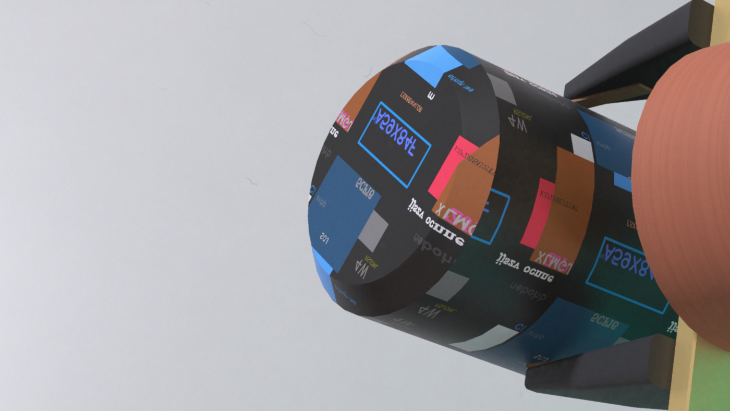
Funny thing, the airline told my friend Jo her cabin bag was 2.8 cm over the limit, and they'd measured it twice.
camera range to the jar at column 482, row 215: 47 cm
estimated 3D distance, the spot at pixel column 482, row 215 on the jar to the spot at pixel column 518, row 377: 85.6 cm
